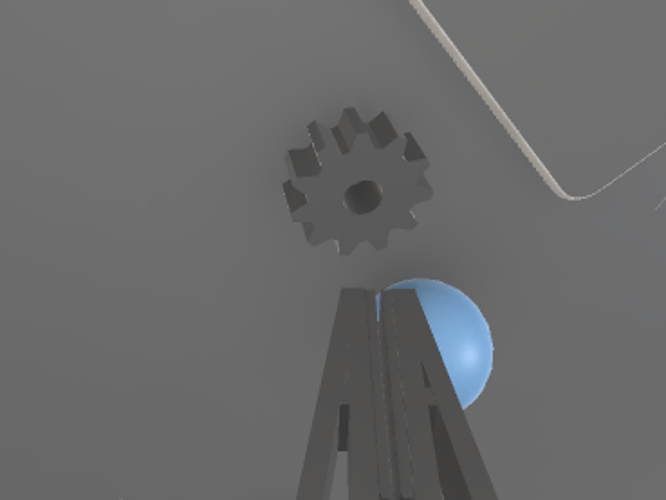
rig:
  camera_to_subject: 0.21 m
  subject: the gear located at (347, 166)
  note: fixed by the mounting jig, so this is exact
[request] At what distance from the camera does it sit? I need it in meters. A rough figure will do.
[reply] 0.21 m
